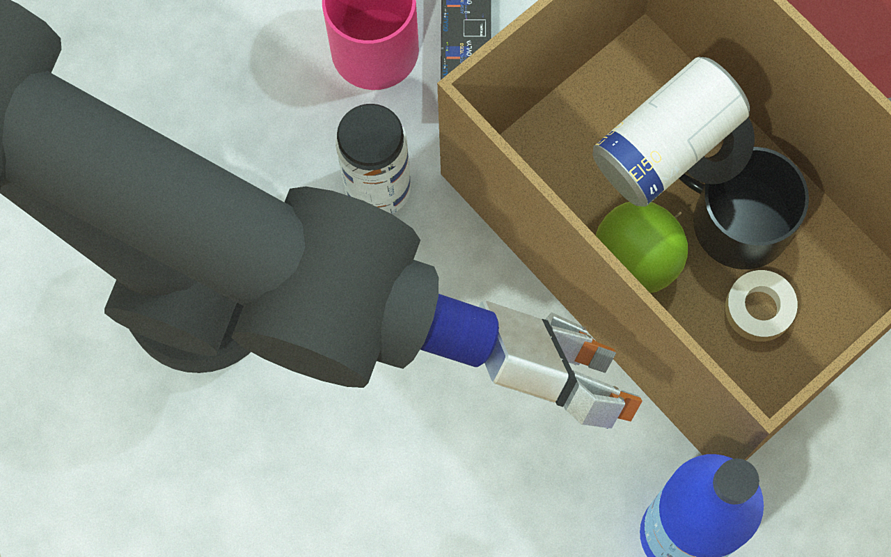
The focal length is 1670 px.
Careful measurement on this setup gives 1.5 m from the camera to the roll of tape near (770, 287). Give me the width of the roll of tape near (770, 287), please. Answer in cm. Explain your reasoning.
Depth = 150.0 cm (from the question)
Opposite edges: (732, 288), (790, 323)
Size in pixels = √((790 − 732)² + (323 − 288)²) = 68 px
True size = depth × size in pixels ÷ focal length = 150.0 × 68 ÷ 1670 = 6.1 cm
